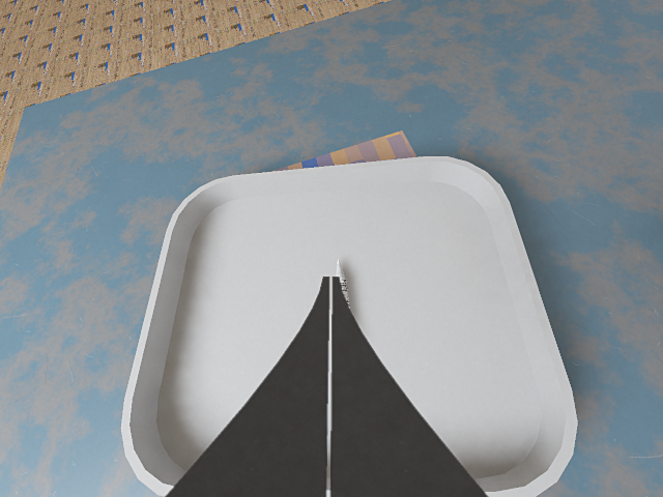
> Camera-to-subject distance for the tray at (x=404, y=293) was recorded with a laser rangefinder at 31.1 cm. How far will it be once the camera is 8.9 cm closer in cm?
22.2
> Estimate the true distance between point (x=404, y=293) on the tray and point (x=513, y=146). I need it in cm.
24.1
